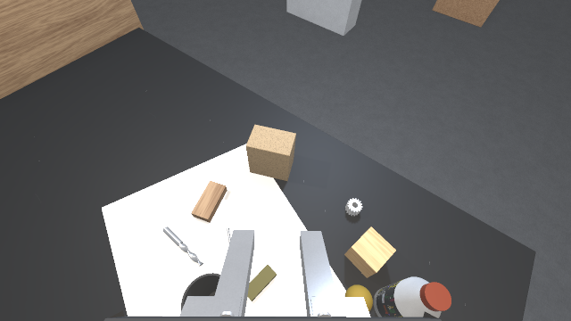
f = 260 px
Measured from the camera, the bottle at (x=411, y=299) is 33 centimeters away.
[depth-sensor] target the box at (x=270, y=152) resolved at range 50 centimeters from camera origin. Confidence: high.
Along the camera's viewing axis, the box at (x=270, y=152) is 50 centimeters out.
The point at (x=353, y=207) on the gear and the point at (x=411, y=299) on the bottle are 21 centimeters apart.
